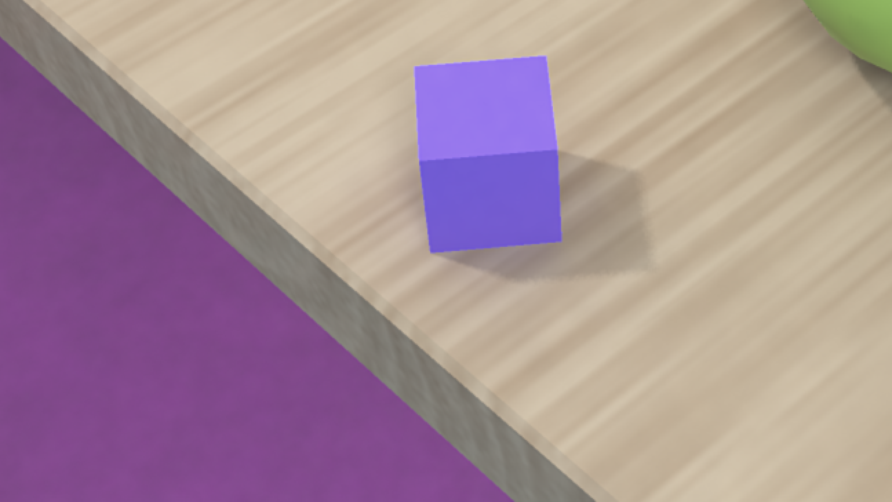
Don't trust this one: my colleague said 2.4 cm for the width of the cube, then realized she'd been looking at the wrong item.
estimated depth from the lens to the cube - 36.5 cm
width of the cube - 2.6 cm
